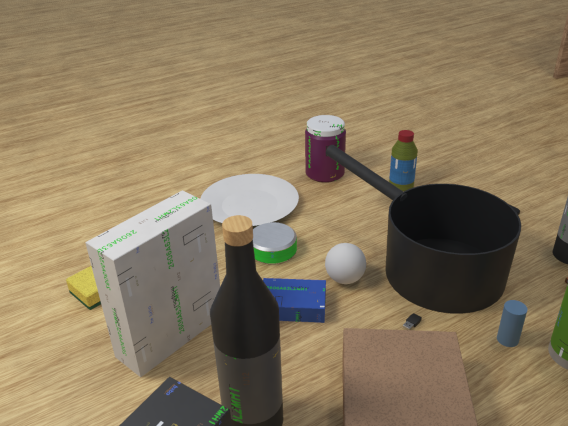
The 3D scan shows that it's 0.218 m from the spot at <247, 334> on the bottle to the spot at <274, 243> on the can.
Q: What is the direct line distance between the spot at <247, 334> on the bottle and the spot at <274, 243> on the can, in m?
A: 0.218 m
